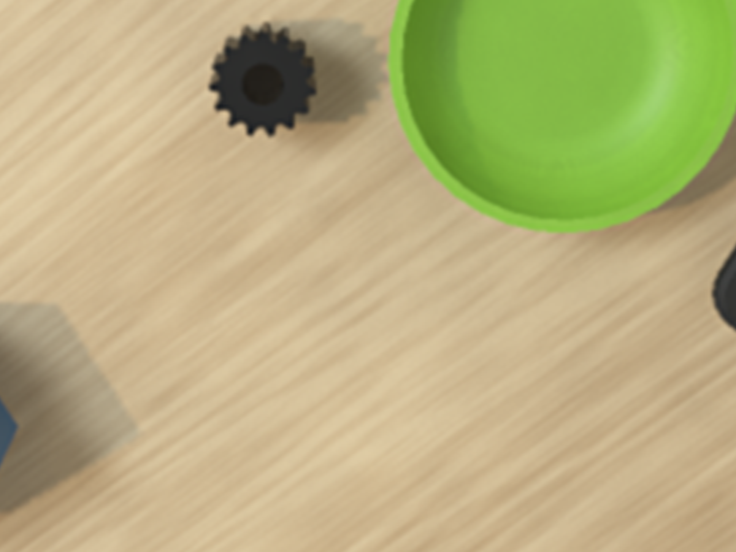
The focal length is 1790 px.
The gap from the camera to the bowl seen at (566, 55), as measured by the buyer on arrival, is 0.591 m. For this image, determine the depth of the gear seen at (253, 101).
~0.571 m

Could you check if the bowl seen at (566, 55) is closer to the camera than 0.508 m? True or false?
False

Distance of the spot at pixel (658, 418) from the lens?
~0.628 m

